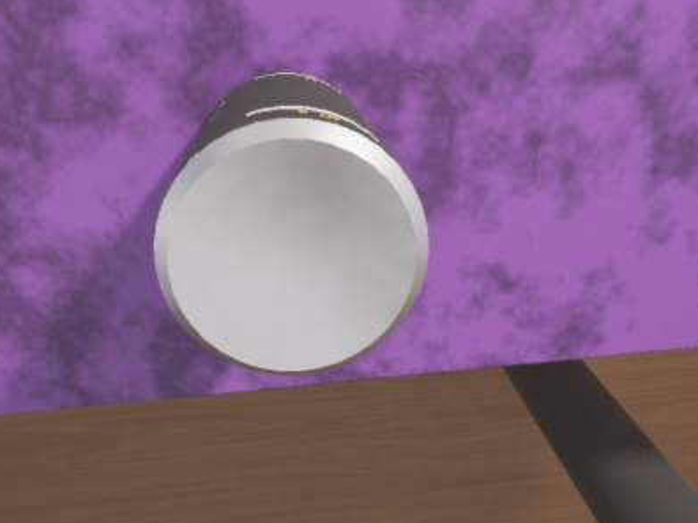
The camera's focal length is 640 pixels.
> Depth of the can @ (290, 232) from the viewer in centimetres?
~16.6 centimetres
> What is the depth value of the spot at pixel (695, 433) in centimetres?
~148.9 centimetres
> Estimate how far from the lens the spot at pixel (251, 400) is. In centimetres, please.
~133.7 centimetres
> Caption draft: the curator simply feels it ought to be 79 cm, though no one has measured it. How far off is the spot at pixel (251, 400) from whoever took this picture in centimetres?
~133.7 centimetres
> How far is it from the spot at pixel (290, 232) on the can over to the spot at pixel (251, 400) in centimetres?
~122.5 centimetres
